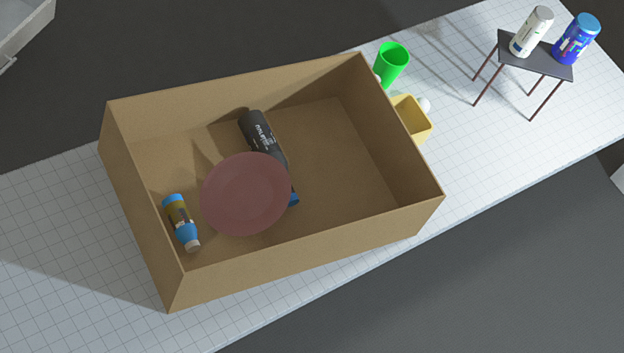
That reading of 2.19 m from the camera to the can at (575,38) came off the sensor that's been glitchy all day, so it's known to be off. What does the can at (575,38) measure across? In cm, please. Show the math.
Distance ≈ 226.0 cm
Edges: (565, 30), (586, 46)
Span in the image = sqrt((586 - 565)^2 + (46 - 30)^2) = 26 px
Focal length ≈ 960 px
Actual span = distance * span in the image / focal length = 226.0 * 26 / 960 = 6.1 cm
